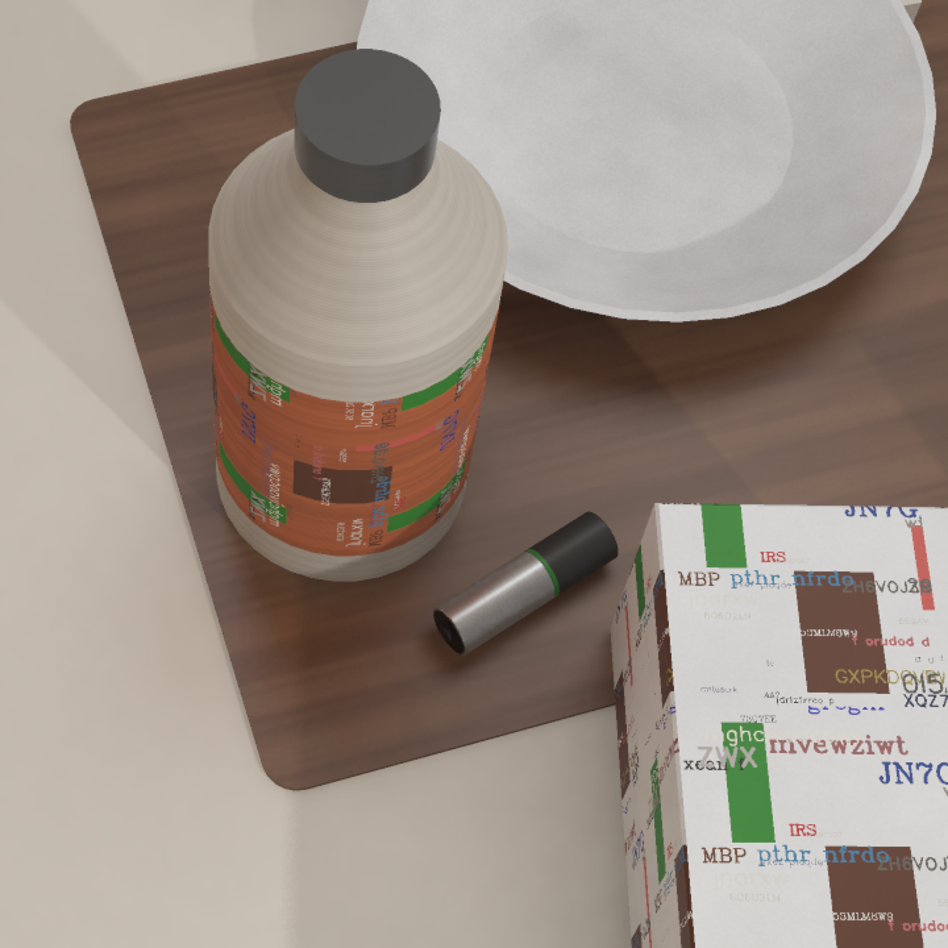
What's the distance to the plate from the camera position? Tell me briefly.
622 millimeters, roughly.
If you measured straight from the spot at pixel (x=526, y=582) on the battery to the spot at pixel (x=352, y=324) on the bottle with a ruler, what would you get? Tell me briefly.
Somewhere around 113 millimeters.
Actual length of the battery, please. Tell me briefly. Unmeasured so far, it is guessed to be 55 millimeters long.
Roughly 52 millimeters.
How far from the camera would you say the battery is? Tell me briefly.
Depth: 541 millimeters.
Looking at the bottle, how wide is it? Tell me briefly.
That'd be about 65 millimeters.
